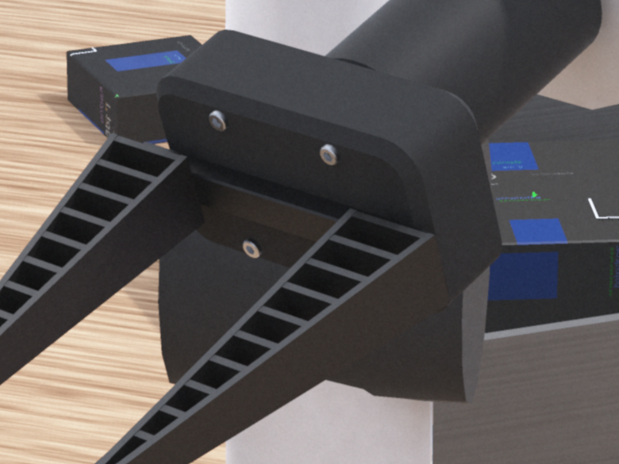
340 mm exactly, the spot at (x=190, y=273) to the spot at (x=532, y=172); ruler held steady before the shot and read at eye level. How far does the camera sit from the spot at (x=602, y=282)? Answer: 1266 mm.
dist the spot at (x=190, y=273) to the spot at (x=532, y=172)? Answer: 340 mm.
